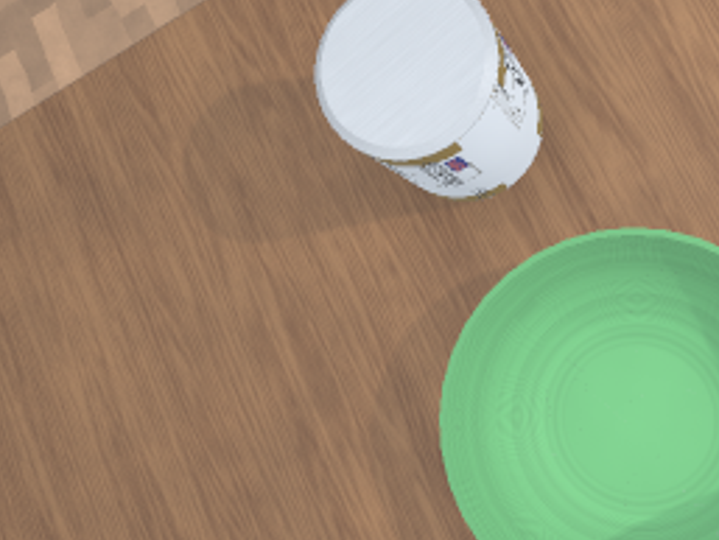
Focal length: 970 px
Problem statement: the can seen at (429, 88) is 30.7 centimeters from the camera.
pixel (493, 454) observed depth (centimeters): 36.3
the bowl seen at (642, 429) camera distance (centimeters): 36
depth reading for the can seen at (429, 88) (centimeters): 30.7
